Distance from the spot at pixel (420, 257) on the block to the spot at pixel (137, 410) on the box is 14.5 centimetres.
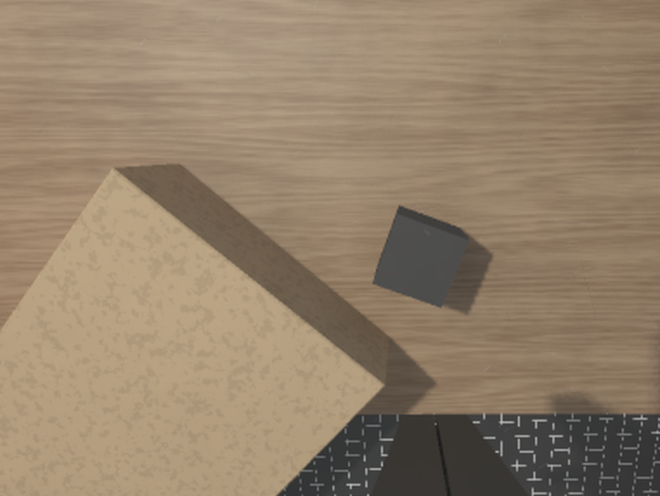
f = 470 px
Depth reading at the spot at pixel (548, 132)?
Depth: 22.3 centimetres.
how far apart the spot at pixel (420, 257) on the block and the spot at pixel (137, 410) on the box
14.5 centimetres
